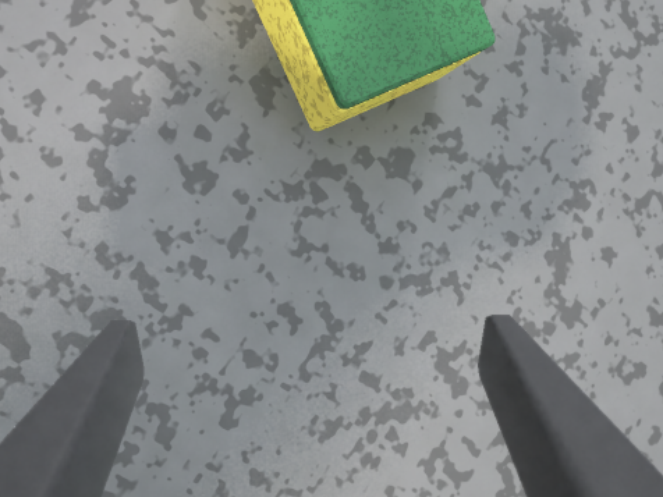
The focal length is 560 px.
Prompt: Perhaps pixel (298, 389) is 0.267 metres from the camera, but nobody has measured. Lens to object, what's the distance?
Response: Pixel (298, 389) sits about 0.206 metres away.

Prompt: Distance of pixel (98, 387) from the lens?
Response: Roughly 0.097 metres from the viewpoint.

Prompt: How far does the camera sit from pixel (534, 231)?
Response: 0.233 metres from the camera.

